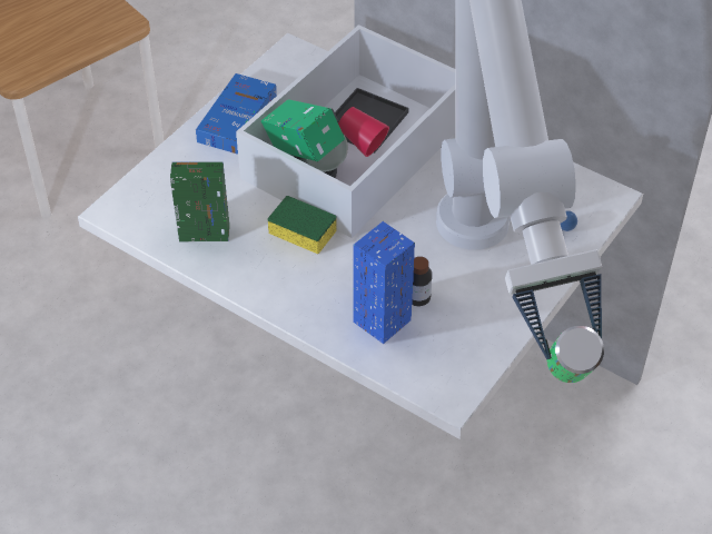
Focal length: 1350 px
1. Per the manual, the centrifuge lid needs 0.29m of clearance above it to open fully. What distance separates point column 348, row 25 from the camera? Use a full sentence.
The distance from the camera to point column 348, row 25 is 4.24m.
